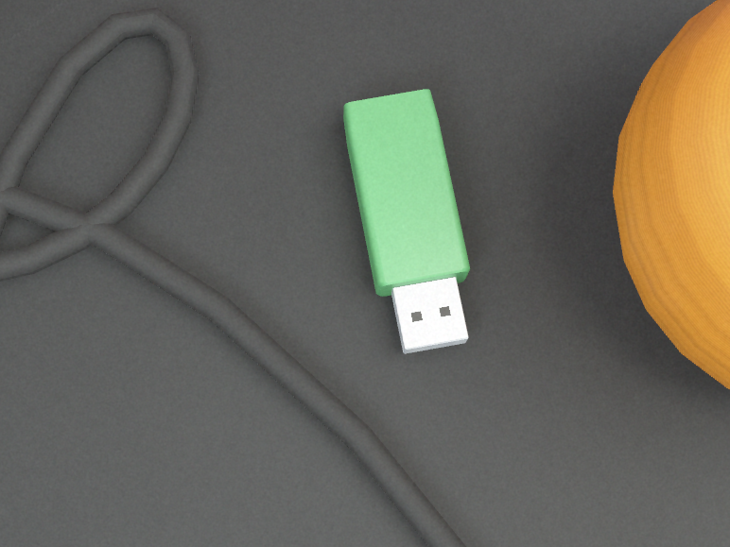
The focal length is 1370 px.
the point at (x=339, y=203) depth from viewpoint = 10.4 inches
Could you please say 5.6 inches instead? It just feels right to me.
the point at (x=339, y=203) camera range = 10.4 inches
